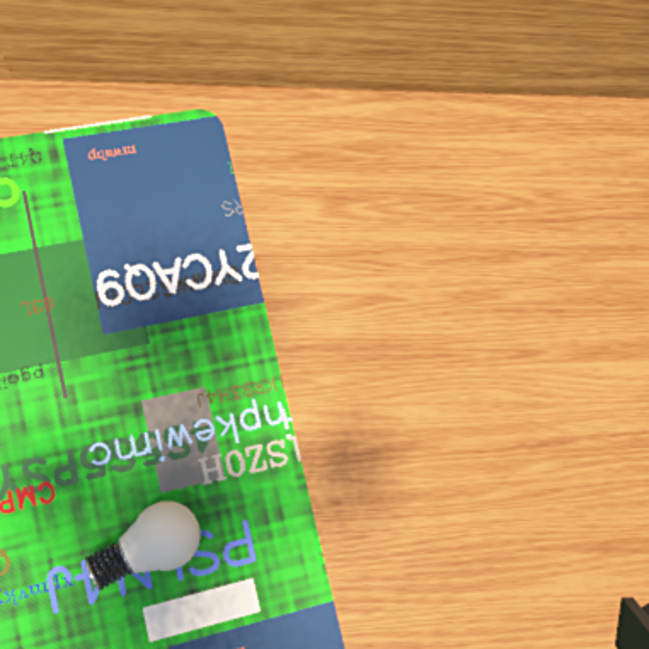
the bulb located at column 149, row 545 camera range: 292 mm
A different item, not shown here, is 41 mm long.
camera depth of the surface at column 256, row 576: 326 mm
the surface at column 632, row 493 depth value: 377 mm
